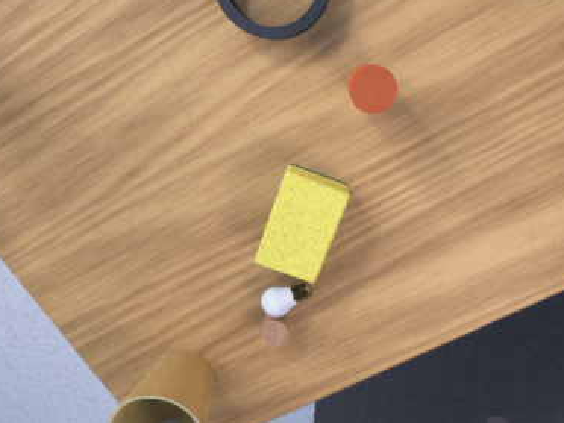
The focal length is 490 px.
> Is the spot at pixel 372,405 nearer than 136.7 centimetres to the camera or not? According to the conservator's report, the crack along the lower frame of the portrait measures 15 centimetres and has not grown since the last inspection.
Yes.
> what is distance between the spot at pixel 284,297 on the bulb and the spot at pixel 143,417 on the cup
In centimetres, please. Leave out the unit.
18.9
